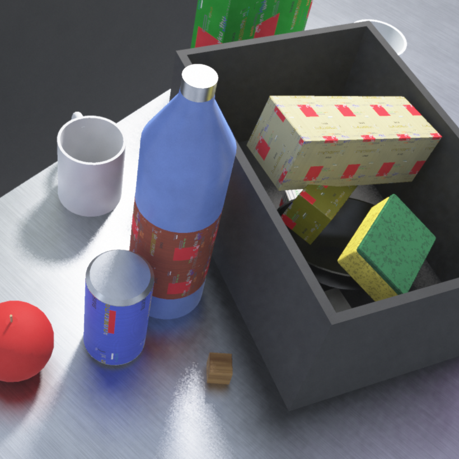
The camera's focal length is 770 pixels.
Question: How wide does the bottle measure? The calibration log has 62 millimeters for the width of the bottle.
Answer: I'll go with the given 62 millimeters.

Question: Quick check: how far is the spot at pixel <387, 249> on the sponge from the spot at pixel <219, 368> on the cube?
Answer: I get 152 millimeters.

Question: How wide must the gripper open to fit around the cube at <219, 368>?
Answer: 19 millimeters wide.

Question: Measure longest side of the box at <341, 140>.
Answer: 156 millimeters end to end.

